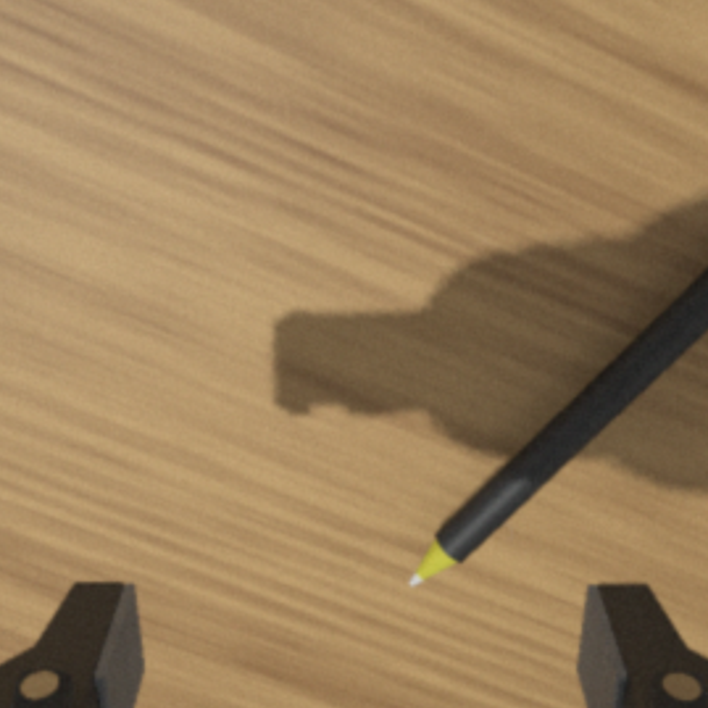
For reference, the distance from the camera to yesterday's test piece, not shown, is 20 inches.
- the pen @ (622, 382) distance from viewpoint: 8 inches
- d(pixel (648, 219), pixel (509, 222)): 1 inch
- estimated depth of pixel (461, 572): 9 inches
